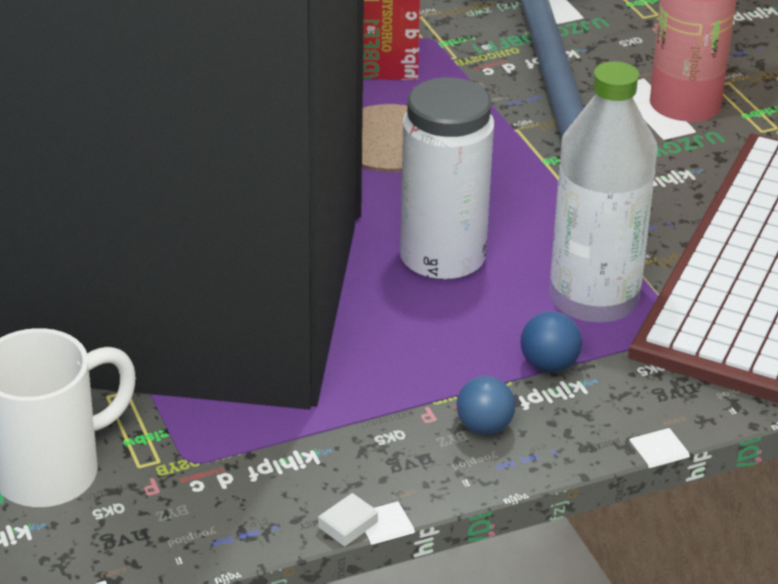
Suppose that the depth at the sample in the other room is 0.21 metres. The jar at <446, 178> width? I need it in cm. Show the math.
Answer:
Distance ≈ 143.0 cm
Opposite edges: (402, 177), (490, 179)
Span in pixels = √((490 − 402)² + (179 − 177)²) = 88 px
Focal length ≈ 1960 px
True span = distance × span in pixels / focal length = 143.0 × 88 / 1960 = 6.4 cm
